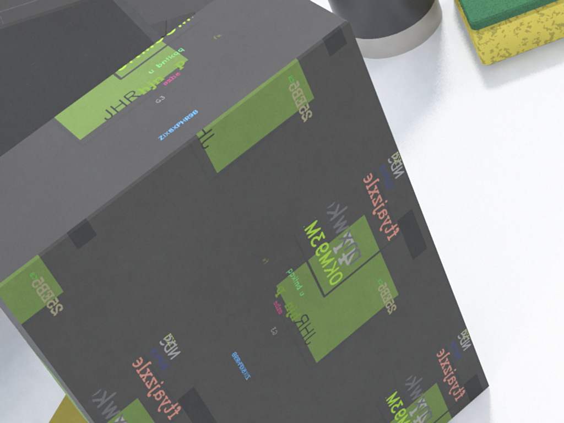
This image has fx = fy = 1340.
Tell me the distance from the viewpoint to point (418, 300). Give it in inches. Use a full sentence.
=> The z-distance from the camera to point (418, 300) is 20.8 inches.
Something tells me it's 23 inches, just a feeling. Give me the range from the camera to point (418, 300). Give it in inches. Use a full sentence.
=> The distance between the lens and point (418, 300) is 20.8 inches.
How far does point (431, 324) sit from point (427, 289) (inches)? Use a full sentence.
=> From point (427, 289) to point (431, 324) it is 0.7 inches.
